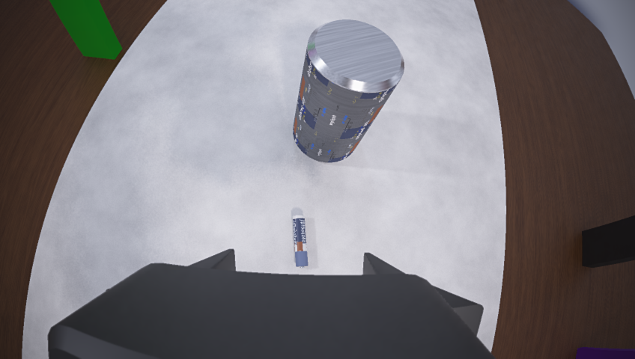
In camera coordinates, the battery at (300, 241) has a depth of 23.4 cm.
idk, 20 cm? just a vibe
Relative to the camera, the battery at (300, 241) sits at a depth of 23.4 cm.
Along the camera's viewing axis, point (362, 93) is 16.3 cm out.
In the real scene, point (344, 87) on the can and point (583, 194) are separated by 204.2 cm, point to point.
